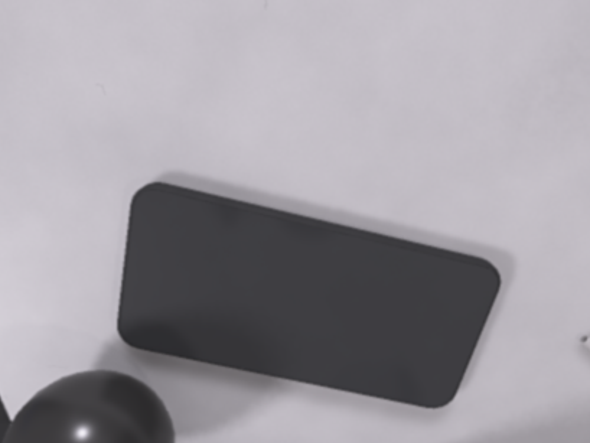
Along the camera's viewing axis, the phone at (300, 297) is 211mm out.
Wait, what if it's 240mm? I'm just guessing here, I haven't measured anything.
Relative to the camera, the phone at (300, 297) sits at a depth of 211mm.
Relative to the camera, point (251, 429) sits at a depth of 240mm.
